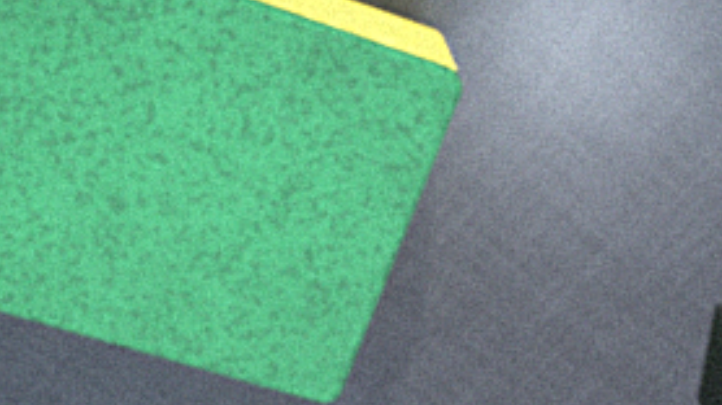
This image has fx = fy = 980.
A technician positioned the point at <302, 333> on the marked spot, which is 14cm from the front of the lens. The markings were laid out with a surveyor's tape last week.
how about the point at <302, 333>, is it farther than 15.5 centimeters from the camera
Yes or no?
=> no
